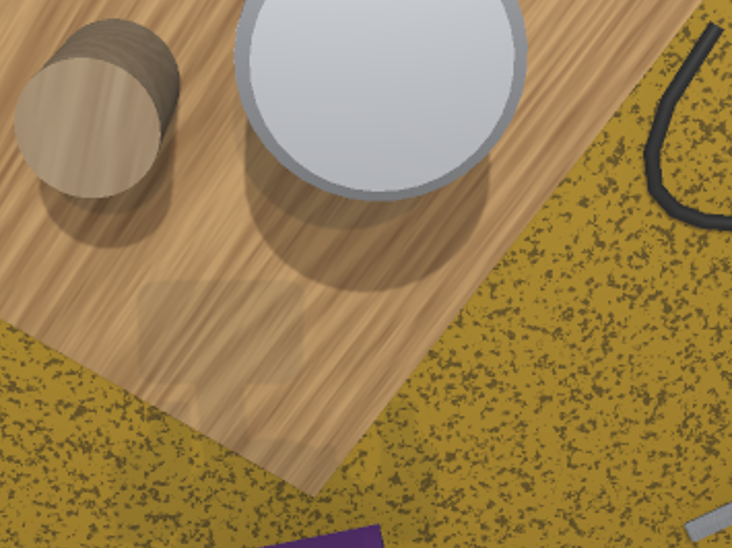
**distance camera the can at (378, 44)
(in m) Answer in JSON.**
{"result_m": 0.306}

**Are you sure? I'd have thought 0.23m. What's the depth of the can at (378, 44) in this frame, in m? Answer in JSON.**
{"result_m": 0.306}

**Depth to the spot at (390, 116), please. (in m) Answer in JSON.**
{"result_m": 0.313}

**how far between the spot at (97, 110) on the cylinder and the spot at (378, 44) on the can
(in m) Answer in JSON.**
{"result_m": 0.097}

